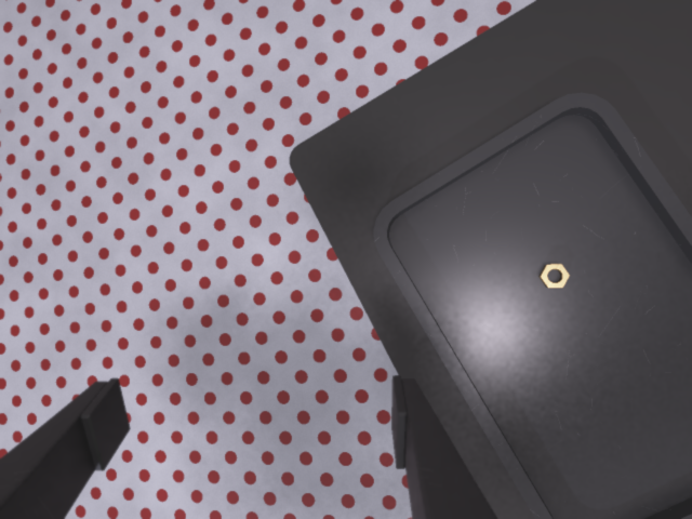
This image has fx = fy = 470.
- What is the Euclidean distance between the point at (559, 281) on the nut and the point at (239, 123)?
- 22 cm
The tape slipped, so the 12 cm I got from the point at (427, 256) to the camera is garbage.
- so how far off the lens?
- 28 cm
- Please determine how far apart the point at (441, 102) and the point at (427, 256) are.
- 10 cm
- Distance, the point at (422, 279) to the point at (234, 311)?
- 12 cm
